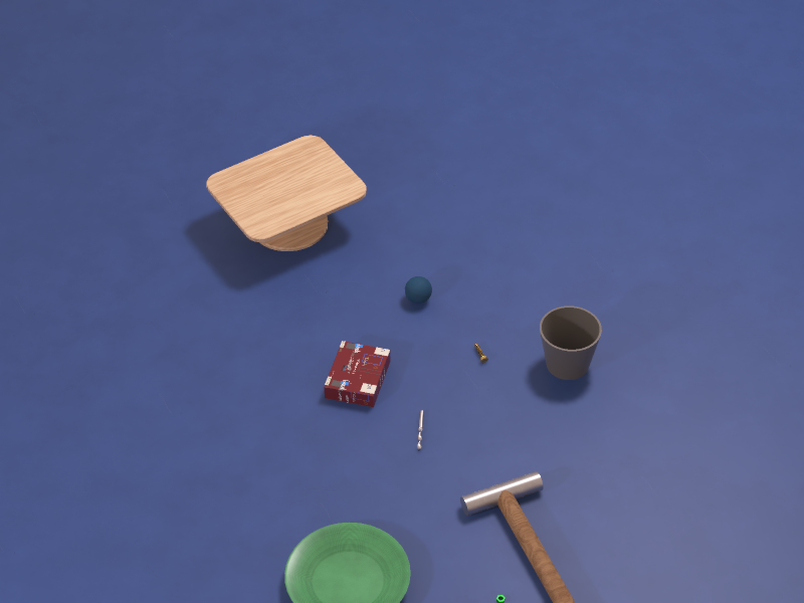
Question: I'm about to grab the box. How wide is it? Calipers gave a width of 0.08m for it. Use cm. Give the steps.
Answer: Actual span ≈ 8.0 cm (given)
There's nothing to calculate: the width is 8.0 cm.
